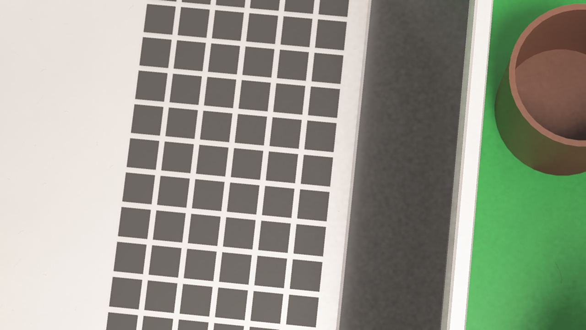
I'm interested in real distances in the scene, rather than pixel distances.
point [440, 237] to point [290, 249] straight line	183 mm.
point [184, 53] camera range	843 mm.
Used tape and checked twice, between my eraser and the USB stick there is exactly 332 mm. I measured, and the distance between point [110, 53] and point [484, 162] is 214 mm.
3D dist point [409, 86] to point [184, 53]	162 mm.
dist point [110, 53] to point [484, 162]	214 mm.
